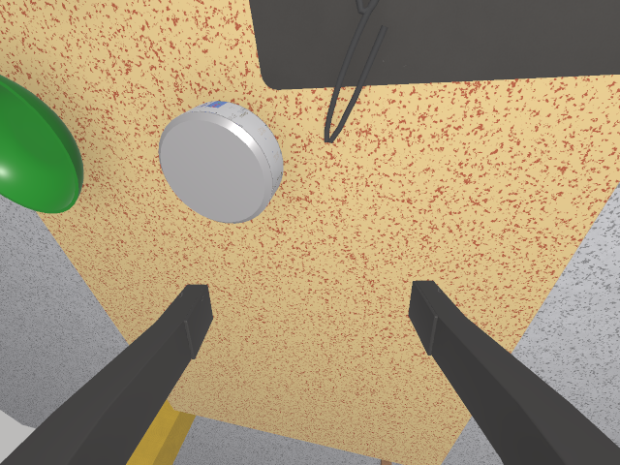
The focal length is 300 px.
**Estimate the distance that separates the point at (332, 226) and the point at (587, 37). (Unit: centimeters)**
18.4

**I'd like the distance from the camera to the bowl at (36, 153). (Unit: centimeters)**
27.4

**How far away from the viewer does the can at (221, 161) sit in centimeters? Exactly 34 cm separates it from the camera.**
34

